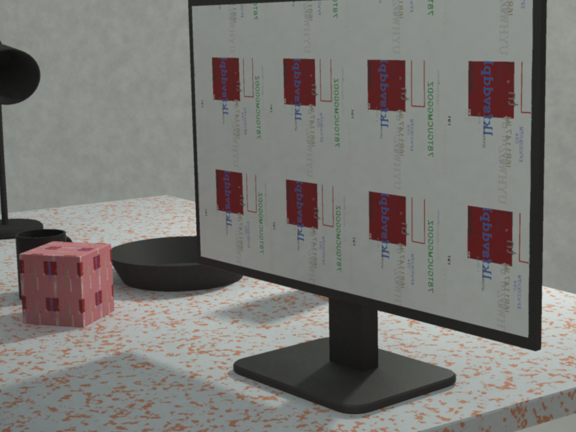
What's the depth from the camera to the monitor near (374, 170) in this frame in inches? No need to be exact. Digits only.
46
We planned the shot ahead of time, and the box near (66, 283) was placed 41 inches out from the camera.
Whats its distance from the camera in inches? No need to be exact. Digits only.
41
